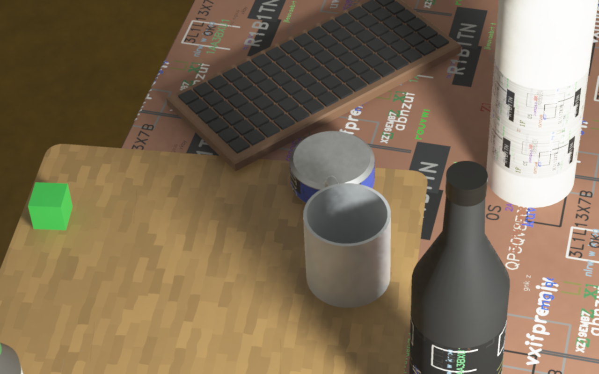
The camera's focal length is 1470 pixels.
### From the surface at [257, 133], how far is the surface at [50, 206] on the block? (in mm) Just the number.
229

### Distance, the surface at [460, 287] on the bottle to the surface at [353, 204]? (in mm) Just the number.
290

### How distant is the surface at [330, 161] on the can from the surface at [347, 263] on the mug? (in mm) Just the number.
164

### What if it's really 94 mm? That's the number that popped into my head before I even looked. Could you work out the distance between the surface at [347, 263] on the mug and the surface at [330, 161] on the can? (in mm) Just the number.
164

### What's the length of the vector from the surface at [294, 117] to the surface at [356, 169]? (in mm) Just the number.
118

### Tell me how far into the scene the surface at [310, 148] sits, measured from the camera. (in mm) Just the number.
1468

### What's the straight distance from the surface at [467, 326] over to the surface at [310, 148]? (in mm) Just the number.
397

